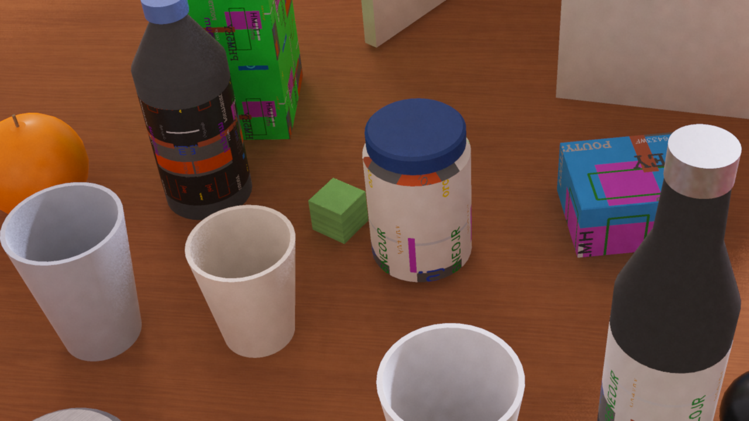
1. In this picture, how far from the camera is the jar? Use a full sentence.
The camera is separated from the jar by 0.642 metres.
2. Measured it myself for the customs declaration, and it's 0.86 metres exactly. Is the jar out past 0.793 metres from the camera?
yes
